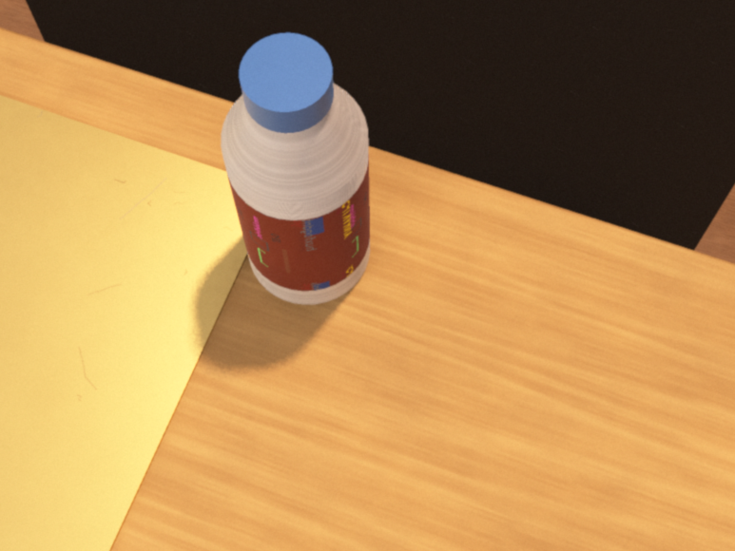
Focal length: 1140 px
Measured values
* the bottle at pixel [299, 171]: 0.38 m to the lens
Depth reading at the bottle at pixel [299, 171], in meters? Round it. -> 0.38 m
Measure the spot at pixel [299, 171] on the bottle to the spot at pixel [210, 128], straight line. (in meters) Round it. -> 0.14 m
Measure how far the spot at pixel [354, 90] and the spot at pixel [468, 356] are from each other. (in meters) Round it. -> 0.74 m
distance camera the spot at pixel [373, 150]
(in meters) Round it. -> 0.5 m
